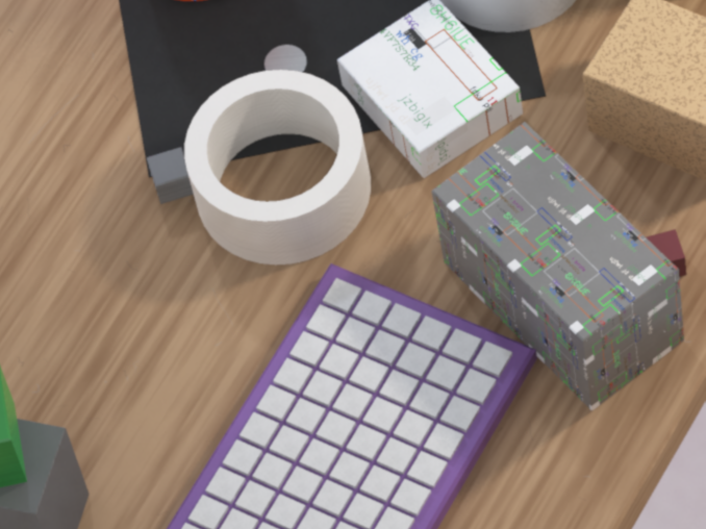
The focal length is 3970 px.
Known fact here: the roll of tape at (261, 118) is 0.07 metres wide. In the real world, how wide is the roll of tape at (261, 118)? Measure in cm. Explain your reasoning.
Physical size: about 7.0 cm (given)
There's nothing to calculate: the width is 7.0 cm.
